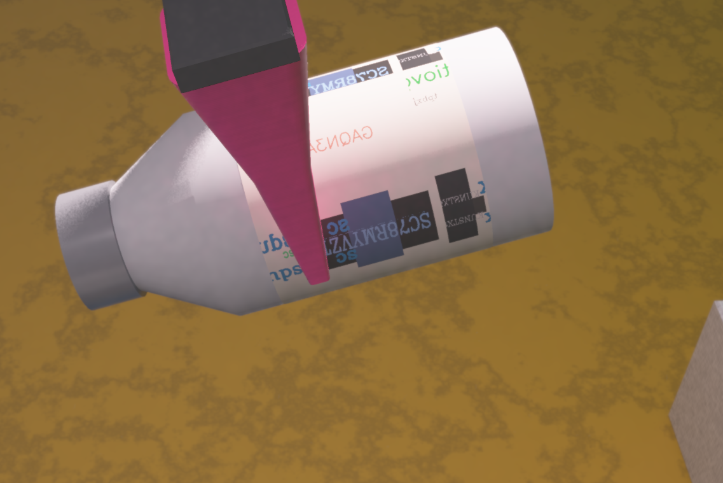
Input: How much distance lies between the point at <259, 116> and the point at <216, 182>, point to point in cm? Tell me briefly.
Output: Estimated: 5.9cm.
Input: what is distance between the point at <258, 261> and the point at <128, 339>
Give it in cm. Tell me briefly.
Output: About 152.1cm.
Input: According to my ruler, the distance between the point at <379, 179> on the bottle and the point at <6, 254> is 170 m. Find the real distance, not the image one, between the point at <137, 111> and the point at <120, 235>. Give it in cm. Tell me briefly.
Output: Around 189.8cm.
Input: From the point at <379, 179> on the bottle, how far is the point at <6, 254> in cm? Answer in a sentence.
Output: I think there's been a mix-up: it looks like 169.3cm, not 170 m.
